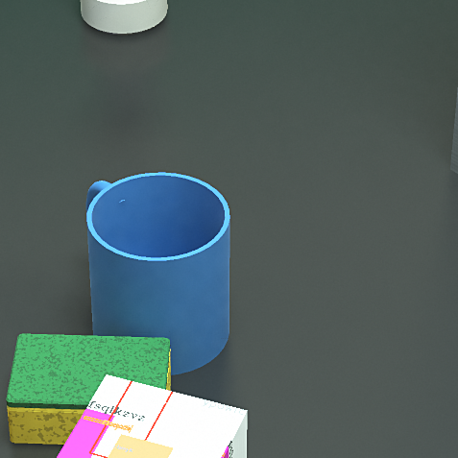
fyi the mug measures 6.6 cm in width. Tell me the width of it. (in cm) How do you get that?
True size ≈ 6.6 cm (your figure)
No estimate is needed, so the answer is 6.6 cm.
